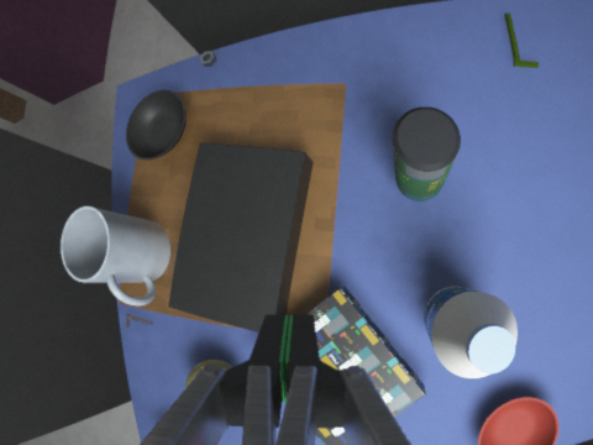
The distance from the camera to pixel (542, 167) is 36.2 cm.
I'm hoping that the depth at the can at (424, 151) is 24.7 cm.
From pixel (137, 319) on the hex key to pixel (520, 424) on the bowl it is 48.2 cm.
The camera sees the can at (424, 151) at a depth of 27 cm.
